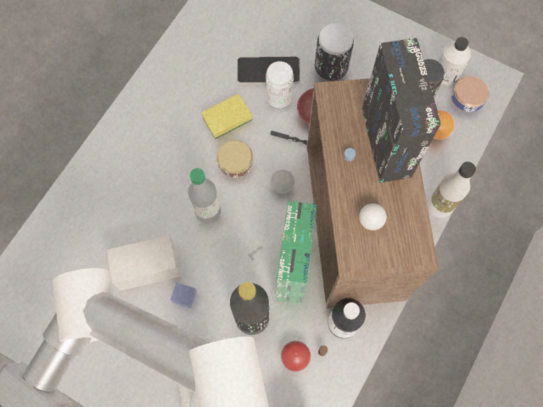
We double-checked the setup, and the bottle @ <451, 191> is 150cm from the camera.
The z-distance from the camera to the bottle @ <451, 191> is 150cm.
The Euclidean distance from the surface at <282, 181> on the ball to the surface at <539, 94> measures 164.2cm.
